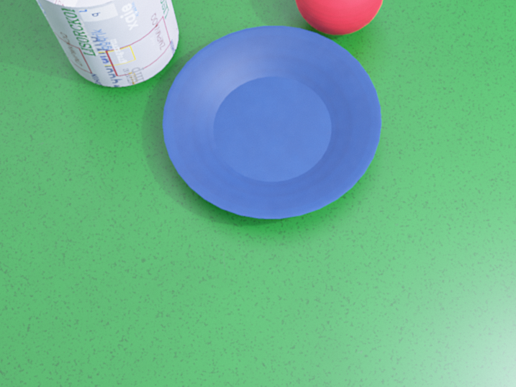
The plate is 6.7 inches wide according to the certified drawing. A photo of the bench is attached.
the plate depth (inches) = 21.2
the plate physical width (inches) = 6.7
